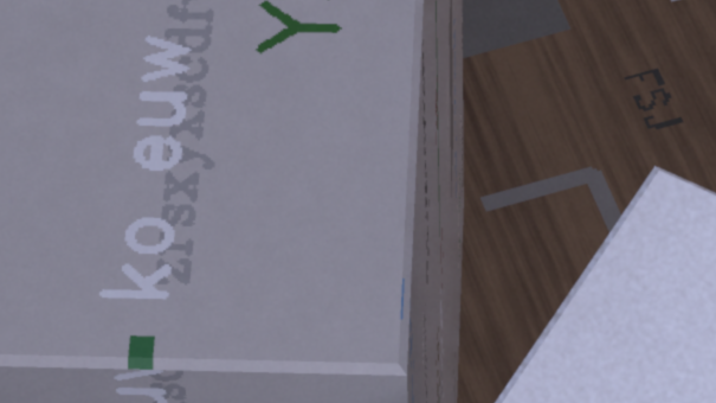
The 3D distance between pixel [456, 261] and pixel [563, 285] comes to 4 centimetres.
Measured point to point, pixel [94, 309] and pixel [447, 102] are 14 centimetres apart.
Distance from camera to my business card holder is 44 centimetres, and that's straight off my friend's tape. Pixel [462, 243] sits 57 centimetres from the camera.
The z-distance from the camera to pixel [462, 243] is 57 centimetres.
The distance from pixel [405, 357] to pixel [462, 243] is 24 centimetres.
